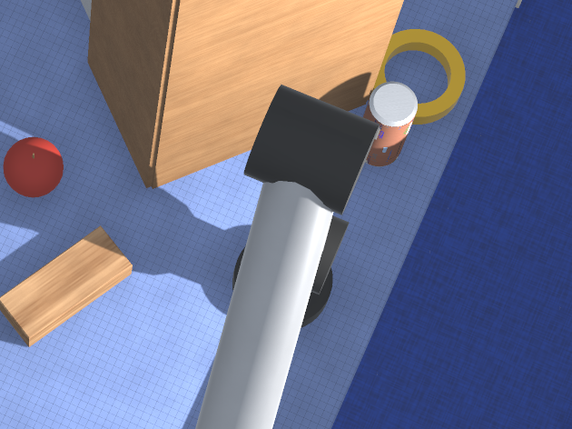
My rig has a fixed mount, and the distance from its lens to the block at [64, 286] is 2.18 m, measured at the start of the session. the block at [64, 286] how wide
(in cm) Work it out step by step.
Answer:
Distance = 218.0 cm (your figure)
Endpoints: (48, 263), (81, 309)
Apparent size = sqrt((81 - 48)^2 + (309 - 263)^2) = 57 px
Focal length ≈ 2560 px
True size = distance * apparent size / focal length = 218.0 * 57 / 2560 = 4.9 cm
